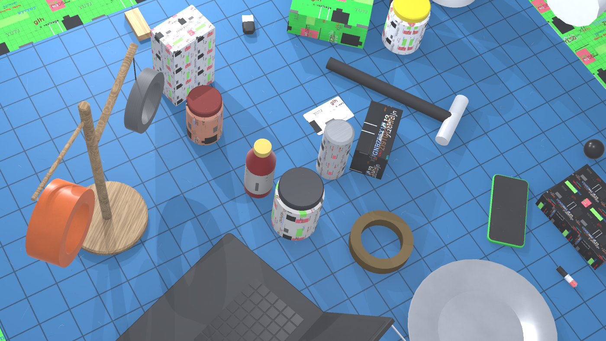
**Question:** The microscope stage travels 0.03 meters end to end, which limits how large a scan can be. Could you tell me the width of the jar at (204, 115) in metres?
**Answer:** 0.06 meters

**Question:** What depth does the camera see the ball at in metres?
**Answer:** 1.67 meters

